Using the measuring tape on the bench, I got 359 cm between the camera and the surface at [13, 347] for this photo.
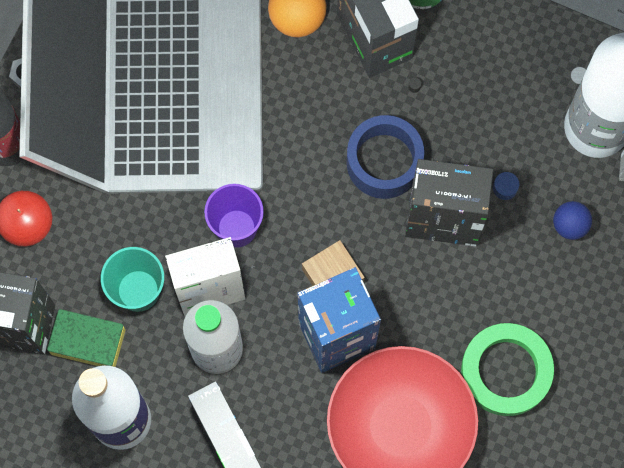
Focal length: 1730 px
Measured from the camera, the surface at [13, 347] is 359 cm away.
